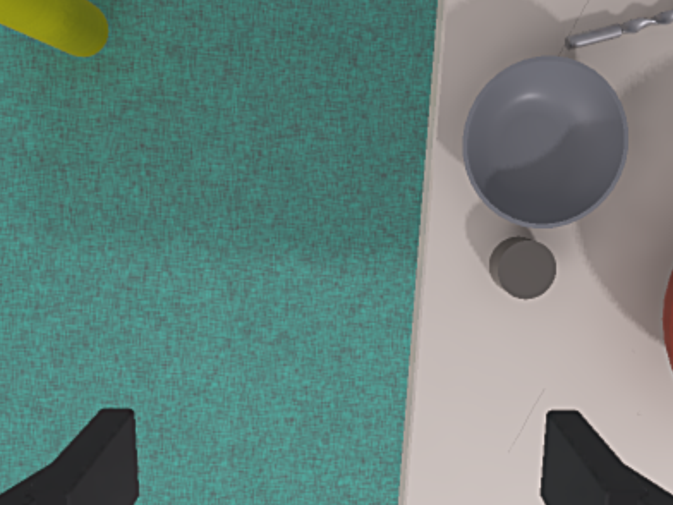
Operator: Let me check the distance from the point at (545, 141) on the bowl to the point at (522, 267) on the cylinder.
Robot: 8.9cm
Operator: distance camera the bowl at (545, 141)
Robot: 42cm
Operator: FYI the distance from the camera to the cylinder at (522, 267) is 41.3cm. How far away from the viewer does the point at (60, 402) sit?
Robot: 112.5cm
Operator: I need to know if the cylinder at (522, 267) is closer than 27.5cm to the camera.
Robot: No
